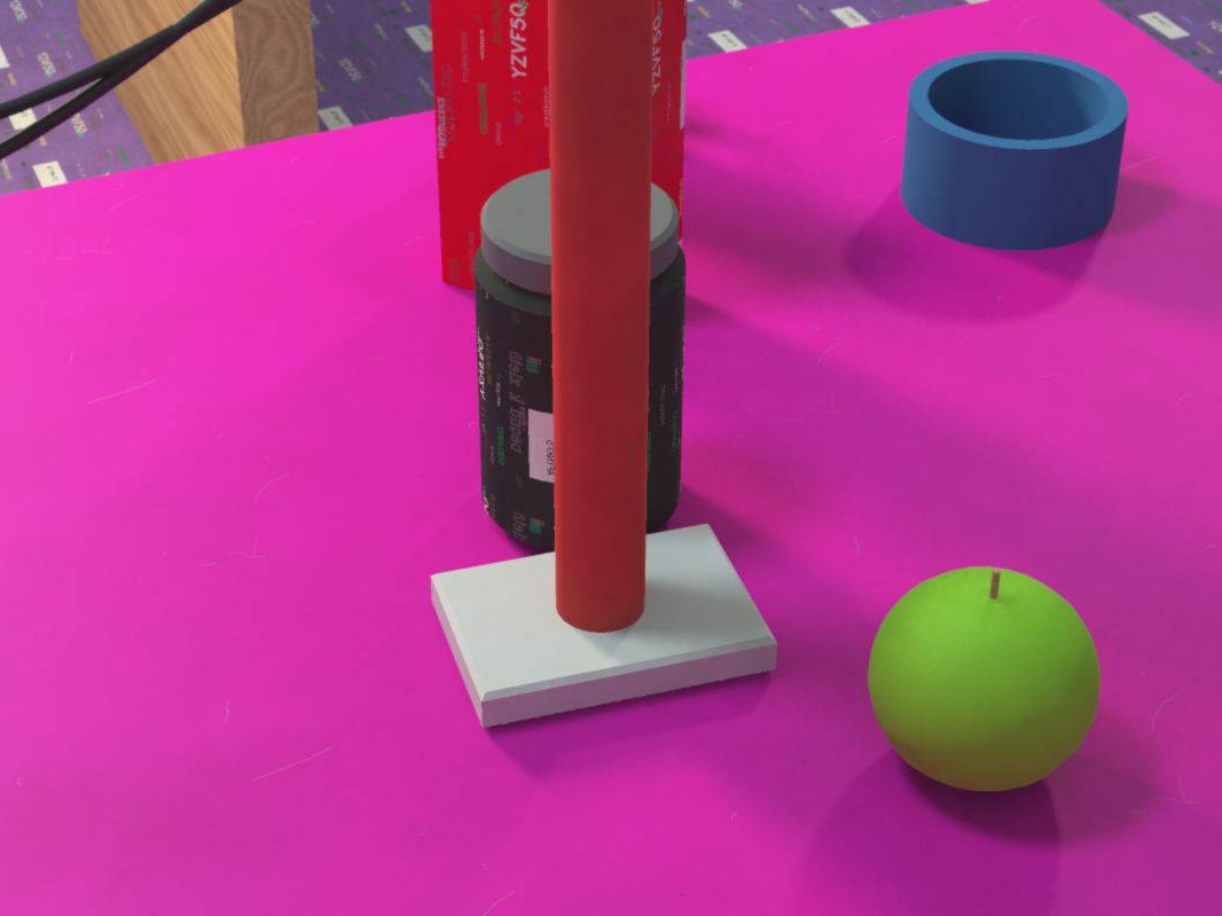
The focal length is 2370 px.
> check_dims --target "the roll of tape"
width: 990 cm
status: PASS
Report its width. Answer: It looks closer to 9 cm, so I'd double-check that 990 cm.
